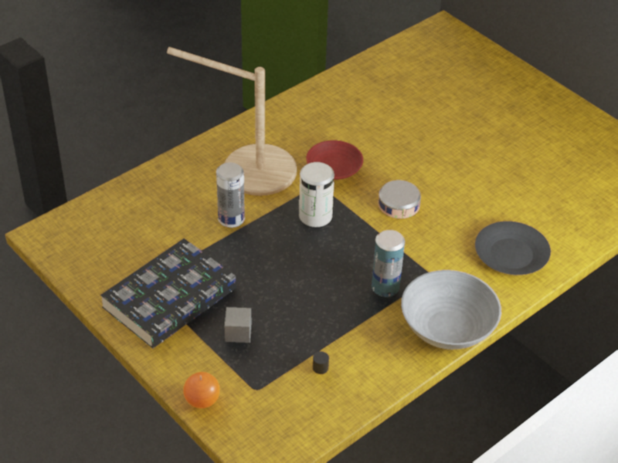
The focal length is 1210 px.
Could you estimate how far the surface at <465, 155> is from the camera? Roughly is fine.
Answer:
about 9 feet
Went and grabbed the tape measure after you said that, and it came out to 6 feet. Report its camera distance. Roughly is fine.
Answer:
6 feet
